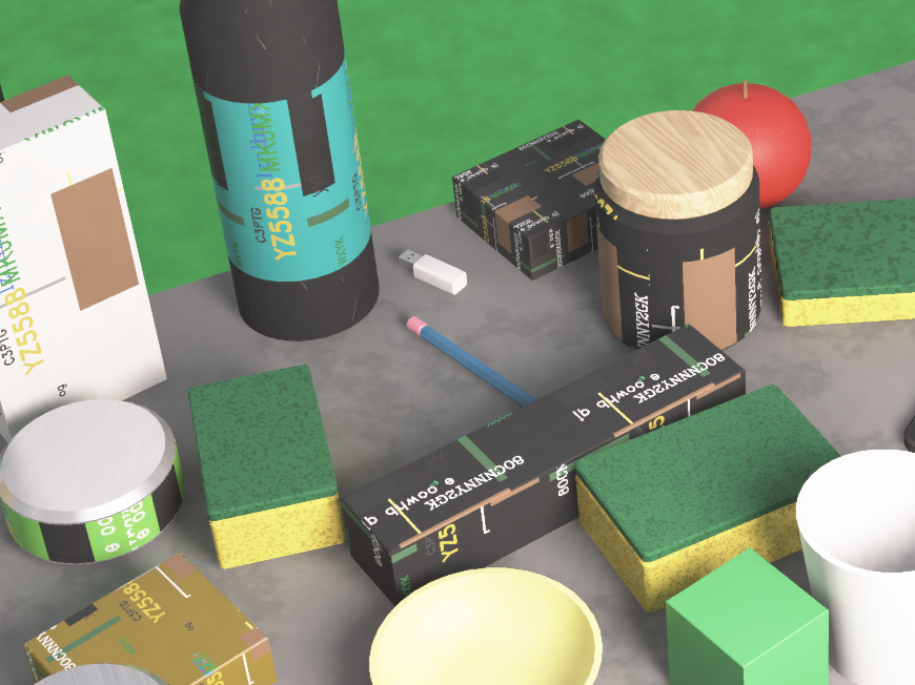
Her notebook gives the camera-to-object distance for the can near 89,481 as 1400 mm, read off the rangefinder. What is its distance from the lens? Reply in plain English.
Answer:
Depth: 1400 mm.
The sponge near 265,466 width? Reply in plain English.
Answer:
81 mm wide.
